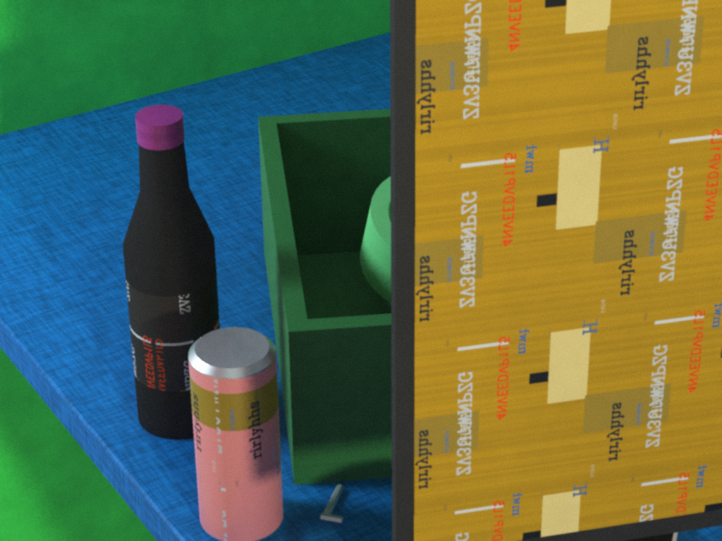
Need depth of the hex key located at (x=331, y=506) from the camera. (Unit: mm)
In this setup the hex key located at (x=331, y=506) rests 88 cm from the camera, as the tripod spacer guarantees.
It's 880 millimetres, as stated.

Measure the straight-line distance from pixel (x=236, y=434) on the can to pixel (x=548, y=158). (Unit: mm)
It comes to 273 millimetres.

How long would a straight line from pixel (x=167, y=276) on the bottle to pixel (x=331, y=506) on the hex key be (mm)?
132 millimetres

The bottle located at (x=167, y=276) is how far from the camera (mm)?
882 millimetres from the camera.

